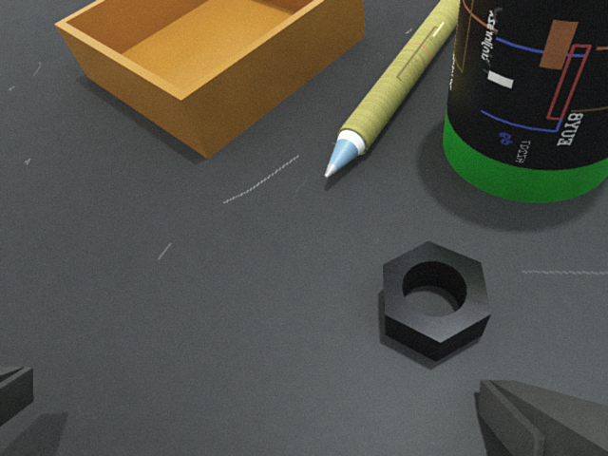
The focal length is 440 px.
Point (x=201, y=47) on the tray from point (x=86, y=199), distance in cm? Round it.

Around 10 centimetres

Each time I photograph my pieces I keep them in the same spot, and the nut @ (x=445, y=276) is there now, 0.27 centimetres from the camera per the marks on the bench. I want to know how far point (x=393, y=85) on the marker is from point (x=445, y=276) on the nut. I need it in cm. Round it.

Around 8 centimetres

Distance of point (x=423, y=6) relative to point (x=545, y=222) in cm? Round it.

Around 14 centimetres

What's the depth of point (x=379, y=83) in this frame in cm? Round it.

Around 17 centimetres

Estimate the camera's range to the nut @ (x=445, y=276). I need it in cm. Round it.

I think there's been a mix-up: it looks like 12 centimetres, not 0.27 centimetres.

